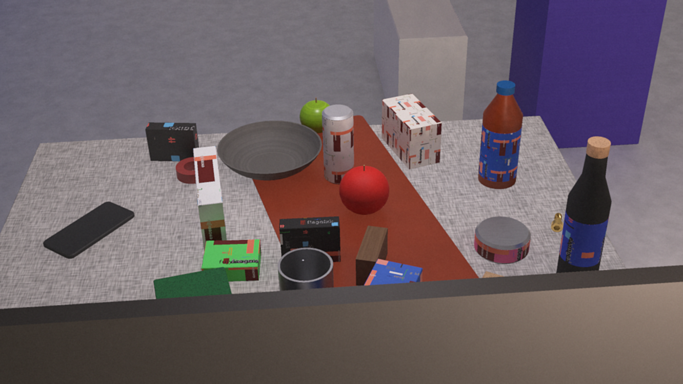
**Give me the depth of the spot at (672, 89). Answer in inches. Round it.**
143

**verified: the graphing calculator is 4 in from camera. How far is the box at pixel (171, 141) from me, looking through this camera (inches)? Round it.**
61

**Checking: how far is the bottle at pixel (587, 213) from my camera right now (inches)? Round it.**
46

